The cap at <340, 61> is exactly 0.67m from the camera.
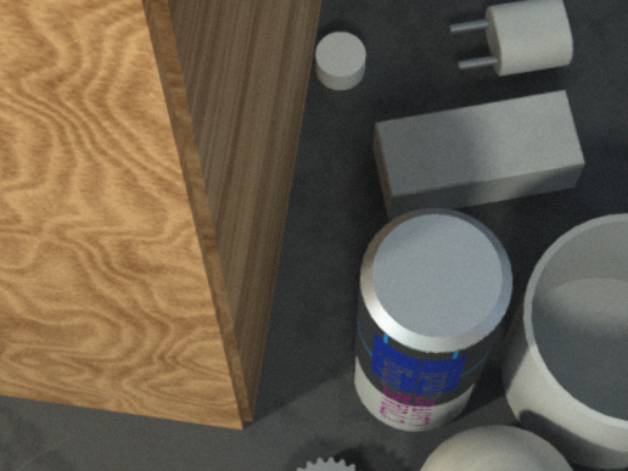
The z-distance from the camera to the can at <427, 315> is 0.5m.
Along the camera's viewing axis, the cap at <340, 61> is 0.67m out.
